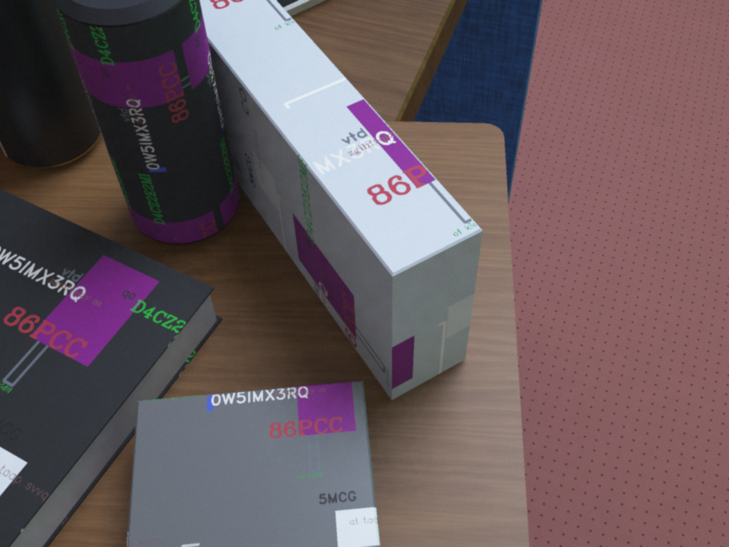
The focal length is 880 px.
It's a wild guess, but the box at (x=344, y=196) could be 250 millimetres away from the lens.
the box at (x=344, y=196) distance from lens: 319 millimetres
